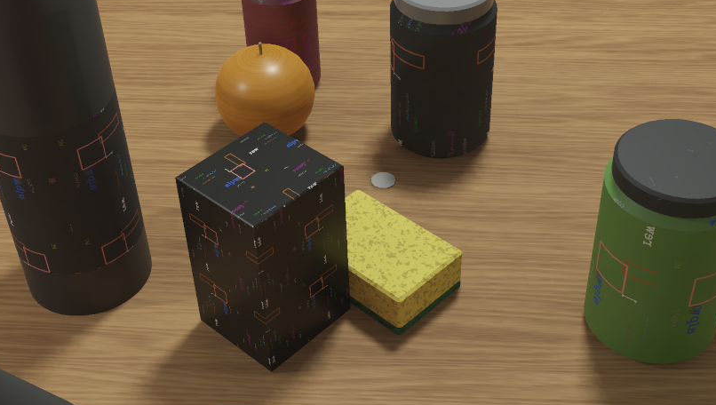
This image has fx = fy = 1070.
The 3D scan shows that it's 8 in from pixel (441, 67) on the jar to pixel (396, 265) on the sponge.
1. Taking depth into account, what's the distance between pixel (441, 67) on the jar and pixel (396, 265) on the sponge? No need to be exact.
8 in
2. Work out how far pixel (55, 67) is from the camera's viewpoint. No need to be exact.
29 in
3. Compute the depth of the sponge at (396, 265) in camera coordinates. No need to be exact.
34 in
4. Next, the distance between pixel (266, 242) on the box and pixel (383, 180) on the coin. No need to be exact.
11 in
